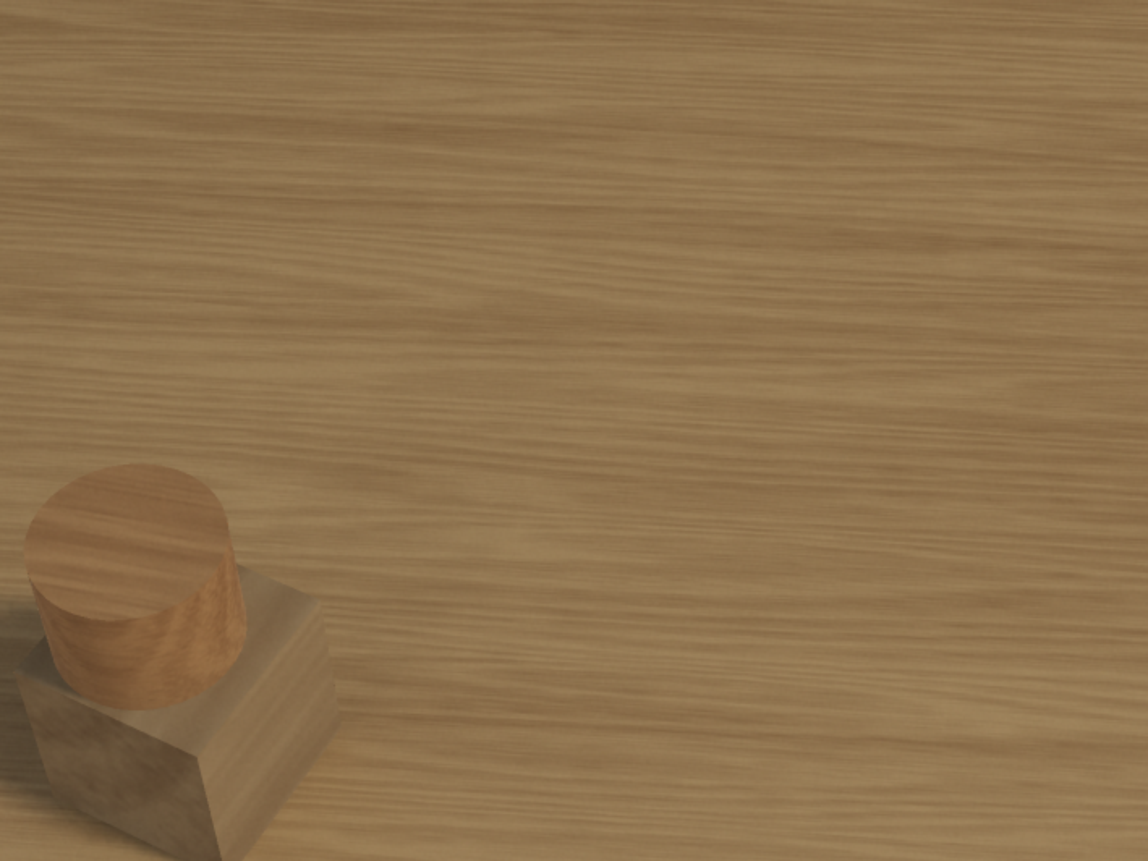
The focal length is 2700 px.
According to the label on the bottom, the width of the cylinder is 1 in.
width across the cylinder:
1 in.
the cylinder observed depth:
13.5 in.
